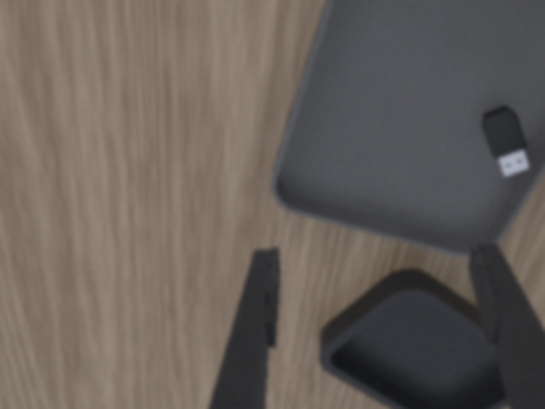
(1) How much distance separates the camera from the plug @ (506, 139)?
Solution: 0.277 metres.
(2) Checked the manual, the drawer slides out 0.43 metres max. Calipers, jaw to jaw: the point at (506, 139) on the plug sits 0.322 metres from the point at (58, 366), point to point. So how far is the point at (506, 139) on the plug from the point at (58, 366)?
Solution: 0.322 metres.
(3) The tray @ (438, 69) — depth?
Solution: 0.268 metres.
